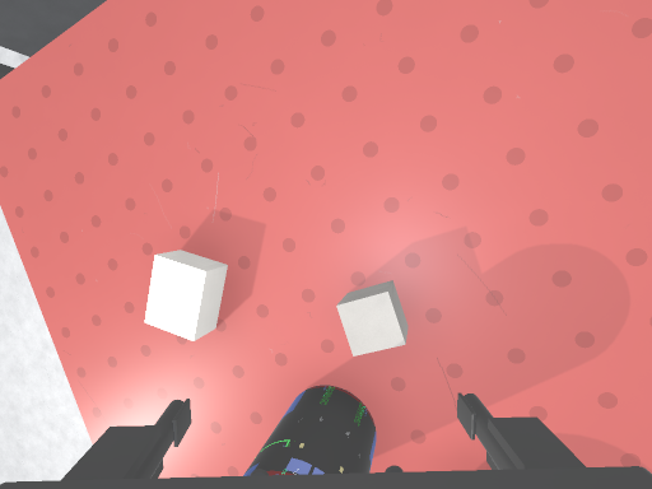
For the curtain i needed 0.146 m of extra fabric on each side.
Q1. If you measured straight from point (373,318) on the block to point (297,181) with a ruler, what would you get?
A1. Approximately 0.12 m

